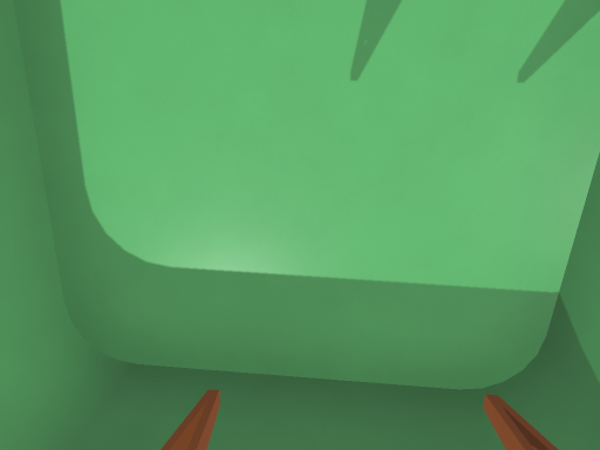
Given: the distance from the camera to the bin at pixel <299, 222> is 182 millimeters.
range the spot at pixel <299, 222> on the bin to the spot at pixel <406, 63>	88 millimeters
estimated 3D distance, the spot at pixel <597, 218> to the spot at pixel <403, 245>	87 millimeters
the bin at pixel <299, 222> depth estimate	182 millimeters
